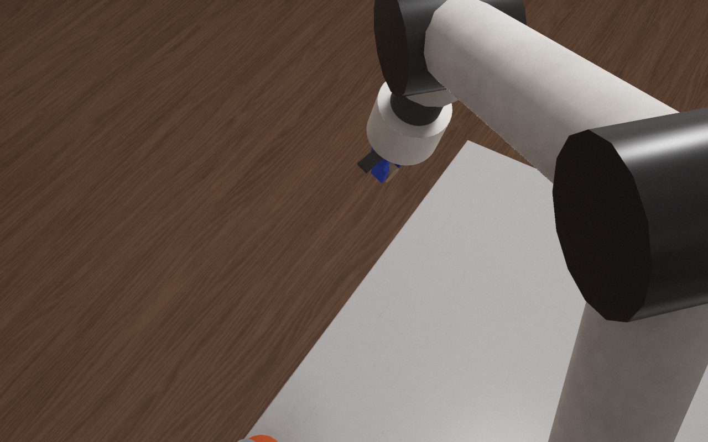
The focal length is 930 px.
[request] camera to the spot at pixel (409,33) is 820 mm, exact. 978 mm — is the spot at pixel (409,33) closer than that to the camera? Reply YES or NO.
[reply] YES
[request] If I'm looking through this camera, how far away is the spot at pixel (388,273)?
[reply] 1491 mm
